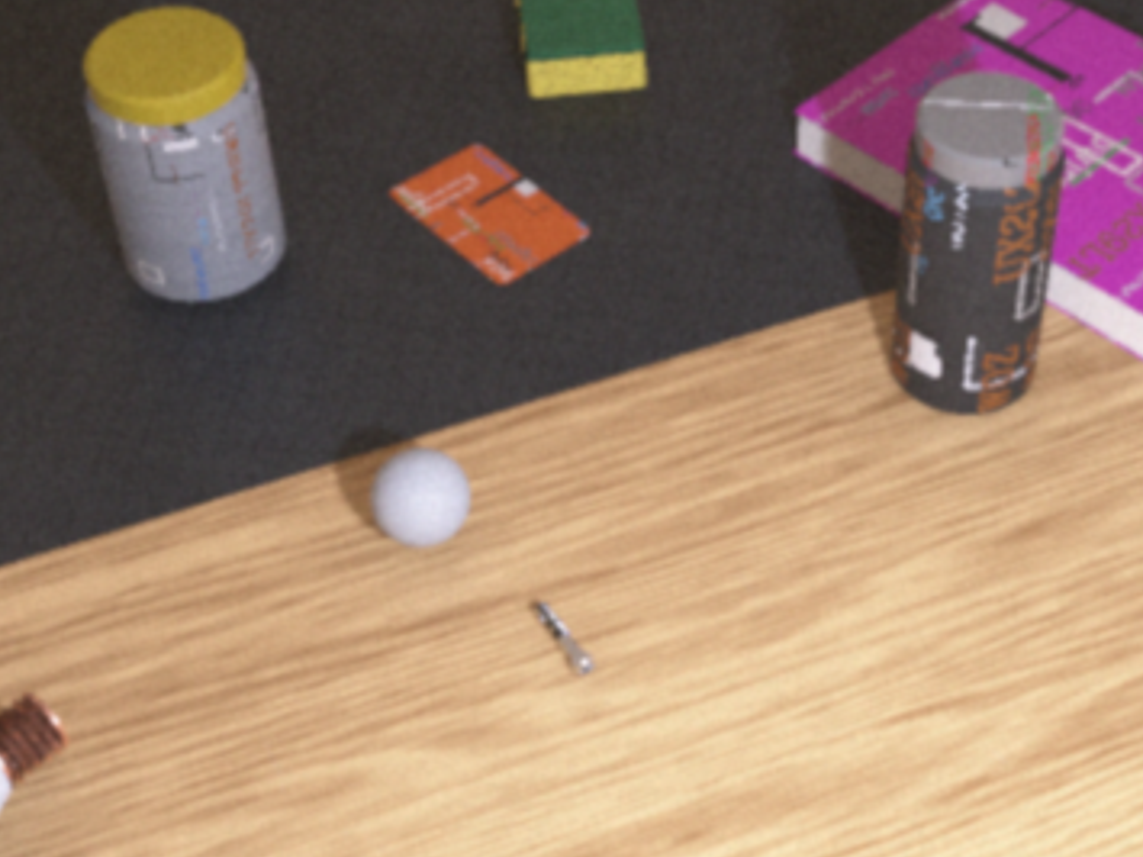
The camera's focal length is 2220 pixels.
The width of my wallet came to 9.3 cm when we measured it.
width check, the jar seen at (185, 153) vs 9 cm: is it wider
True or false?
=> False
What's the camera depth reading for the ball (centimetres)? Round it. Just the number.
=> 87
